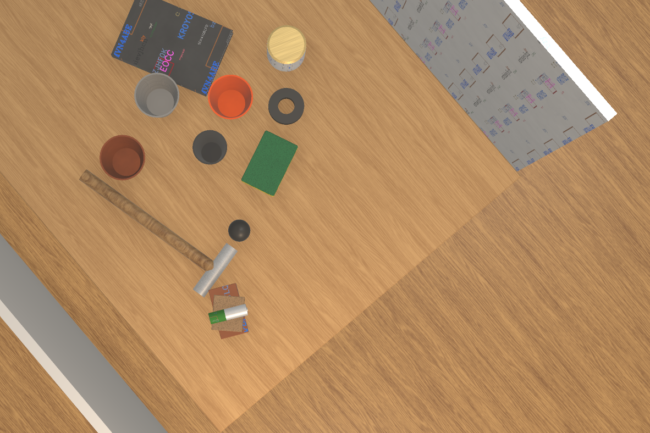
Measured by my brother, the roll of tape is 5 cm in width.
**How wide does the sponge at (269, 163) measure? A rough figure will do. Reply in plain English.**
Width-wise, the sponge at (269, 163) comes in at 5 cm.

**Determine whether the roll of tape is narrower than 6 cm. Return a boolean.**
true

